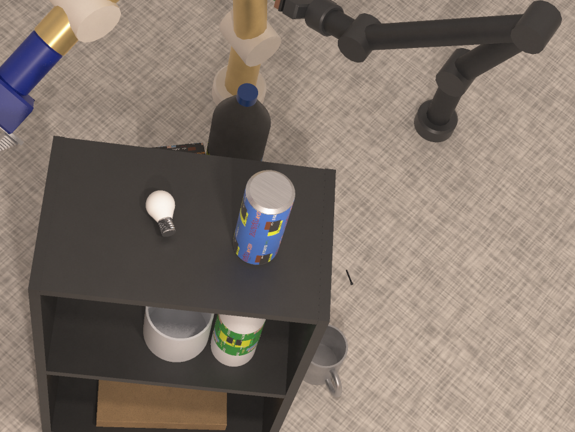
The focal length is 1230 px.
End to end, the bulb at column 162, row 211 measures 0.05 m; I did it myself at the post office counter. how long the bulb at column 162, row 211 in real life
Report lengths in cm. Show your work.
Actual size = 5.0 cm, as given
No estimate is needed, so the answer is 5.0 cm.
